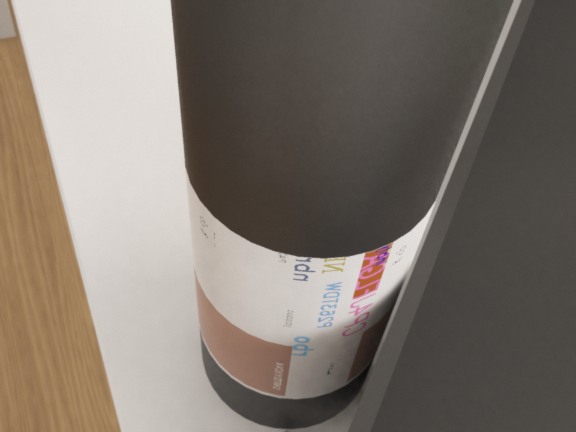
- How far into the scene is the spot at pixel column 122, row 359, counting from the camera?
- 0.352 meters
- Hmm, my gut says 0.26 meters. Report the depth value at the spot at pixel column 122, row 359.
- 0.352 meters
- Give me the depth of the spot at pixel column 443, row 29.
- 0.15 meters
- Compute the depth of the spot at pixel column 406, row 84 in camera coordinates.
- 0.156 meters
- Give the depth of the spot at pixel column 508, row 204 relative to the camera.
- 0.422 meters
